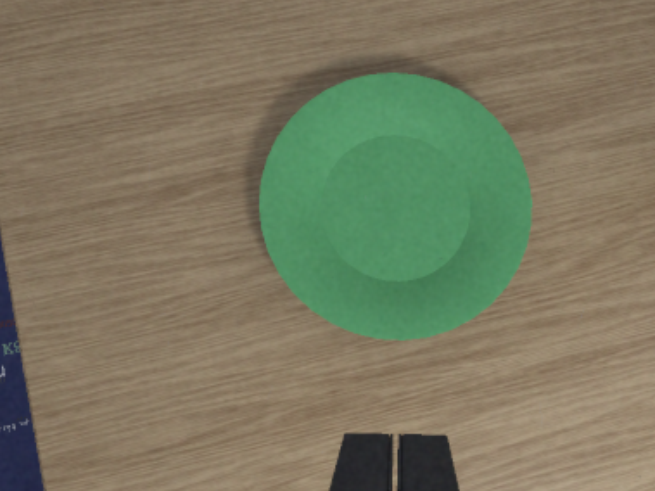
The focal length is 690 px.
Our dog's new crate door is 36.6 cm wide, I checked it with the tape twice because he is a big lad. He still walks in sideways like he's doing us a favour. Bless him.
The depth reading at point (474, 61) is 42.8 cm.
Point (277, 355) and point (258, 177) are 10.5 cm apart.
